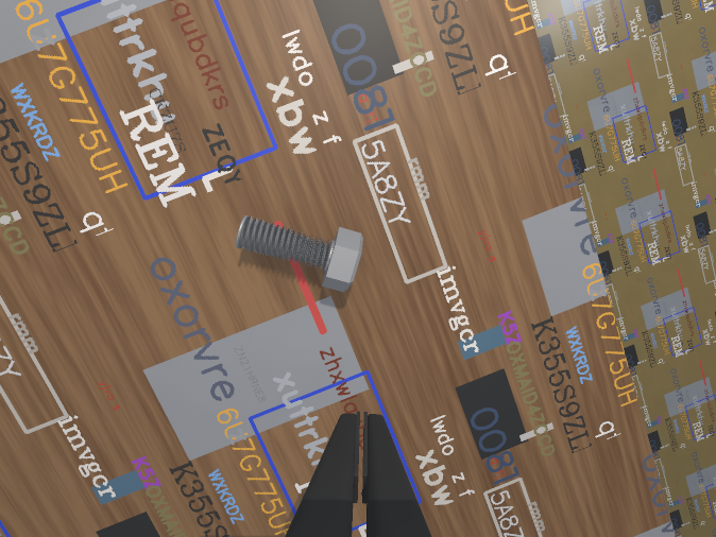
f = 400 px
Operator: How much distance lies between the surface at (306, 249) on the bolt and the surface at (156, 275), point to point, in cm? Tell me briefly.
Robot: My estimate is 9.4 cm.
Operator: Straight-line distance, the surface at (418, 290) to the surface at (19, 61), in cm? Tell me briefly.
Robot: They're about 25.7 cm apart.
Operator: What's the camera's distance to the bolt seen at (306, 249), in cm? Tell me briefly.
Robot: It's roughly 22.6 cm from the lens.
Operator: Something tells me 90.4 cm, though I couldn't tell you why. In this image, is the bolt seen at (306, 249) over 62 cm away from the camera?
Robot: nope
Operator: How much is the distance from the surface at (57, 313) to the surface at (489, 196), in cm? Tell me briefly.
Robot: About 27 cm.
